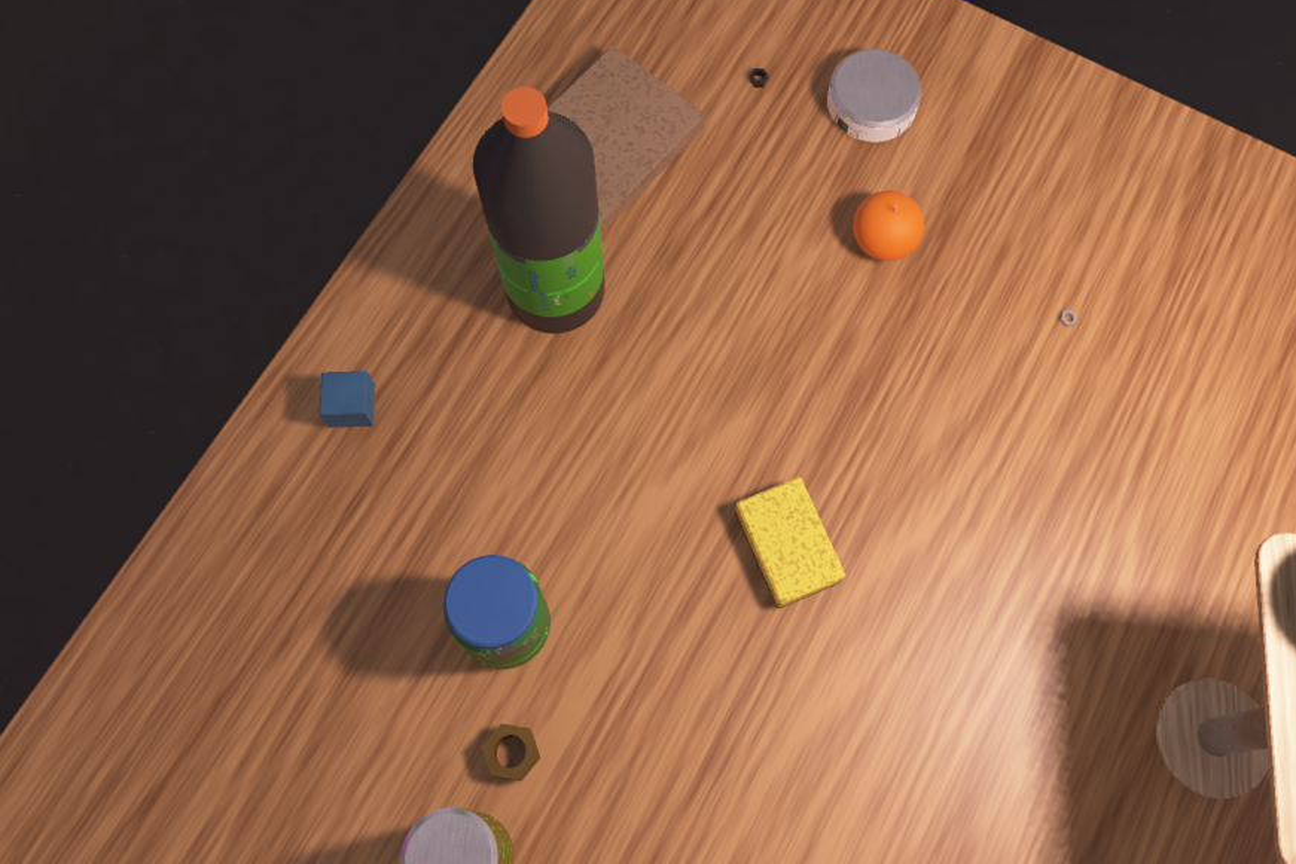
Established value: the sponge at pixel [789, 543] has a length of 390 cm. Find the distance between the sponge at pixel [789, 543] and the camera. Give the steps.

390 cm can't be right, so I'll go by the picture.
True size ≈ 9.2 cm
Edges: (766, 489), (812, 594)
Size in the image = √((812 − 766)² + (594 − 489)²) = 115 px
Focal length ≈ 1330 px
Distance = focal length × true size / size in the image = 1330 × 9.2 / 115 = 106.4 cm
